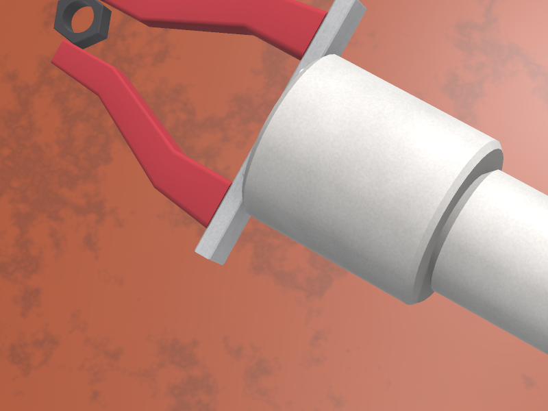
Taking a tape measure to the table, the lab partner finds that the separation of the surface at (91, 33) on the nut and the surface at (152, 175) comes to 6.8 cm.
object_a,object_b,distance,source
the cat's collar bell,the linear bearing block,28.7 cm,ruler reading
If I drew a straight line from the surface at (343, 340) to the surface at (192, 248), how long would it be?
I get 20.8 cm.
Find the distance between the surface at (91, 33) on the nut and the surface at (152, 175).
It comes to 6.8 cm.
